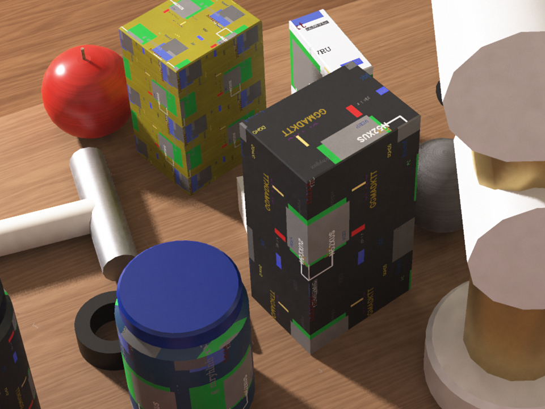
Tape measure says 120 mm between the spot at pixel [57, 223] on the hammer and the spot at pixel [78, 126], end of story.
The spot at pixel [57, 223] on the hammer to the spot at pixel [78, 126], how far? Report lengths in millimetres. 120 mm
